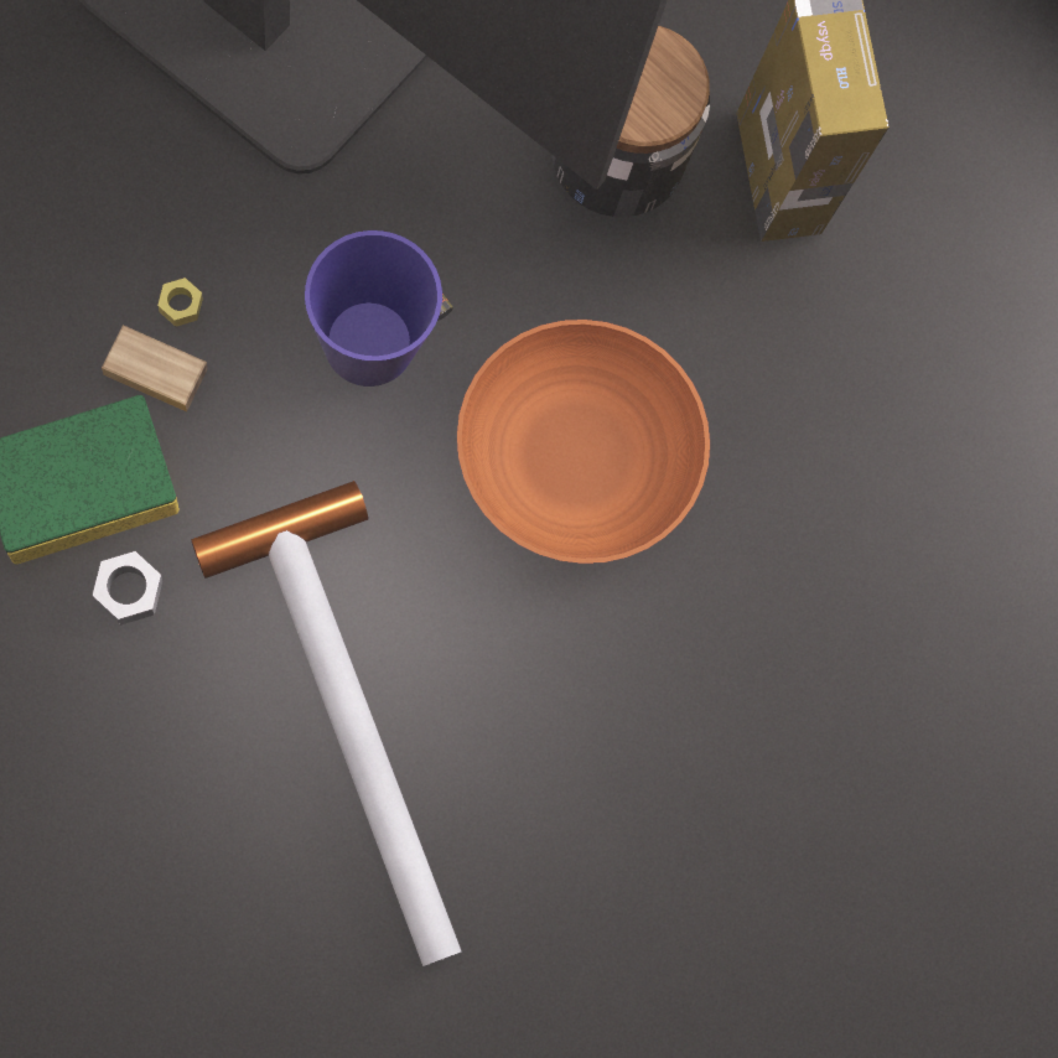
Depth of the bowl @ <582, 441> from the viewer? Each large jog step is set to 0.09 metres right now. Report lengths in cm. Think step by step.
Real span ≈ 15.8 cm
Endpoints: (495, 353), (671, 529)
Span in the image = √((671 − 495)² + (529 − 353)²) = 249 px
Focal length ≈ 2190 px
Distance from the camera = focal length × real span / span in the image = 2190 × 15.8 / 249 = 139.0 cm
